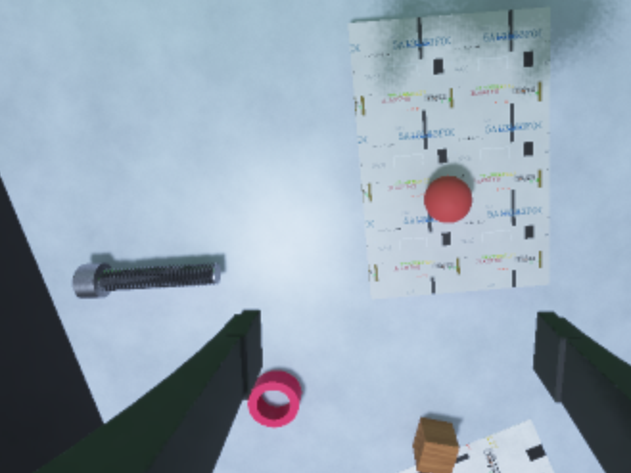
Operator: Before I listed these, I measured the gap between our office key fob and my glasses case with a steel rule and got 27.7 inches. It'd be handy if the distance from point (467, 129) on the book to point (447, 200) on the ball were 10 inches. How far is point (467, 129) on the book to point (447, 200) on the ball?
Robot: approx. 2.8 inches
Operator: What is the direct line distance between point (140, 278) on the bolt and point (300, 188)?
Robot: approx. 6.3 inches
